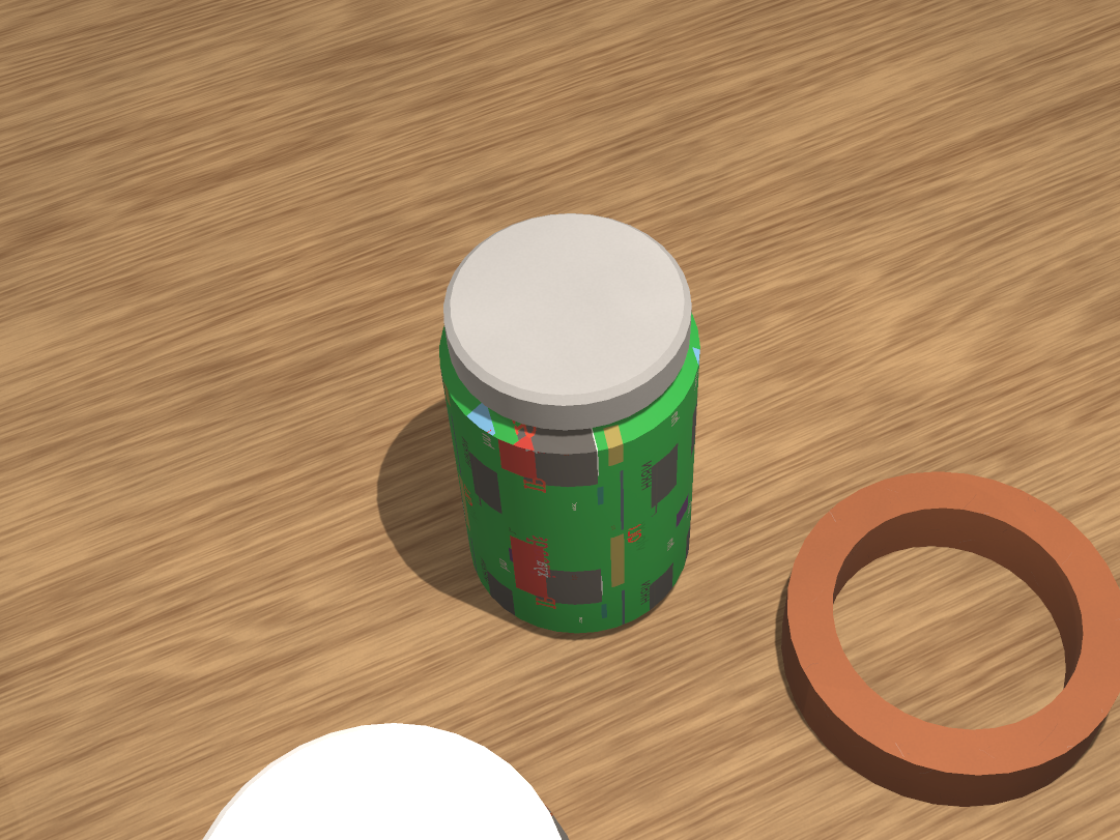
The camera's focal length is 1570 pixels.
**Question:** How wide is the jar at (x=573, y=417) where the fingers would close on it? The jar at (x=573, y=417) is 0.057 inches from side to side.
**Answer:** That 0.057 inches doesn't fit this picture. I'd estimate 2.7 inches.

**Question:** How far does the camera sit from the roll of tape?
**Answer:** 20.1 inches

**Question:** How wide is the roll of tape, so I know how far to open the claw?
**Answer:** 4 inches

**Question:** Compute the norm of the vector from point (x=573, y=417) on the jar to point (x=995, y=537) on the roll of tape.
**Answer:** 6.8 inches

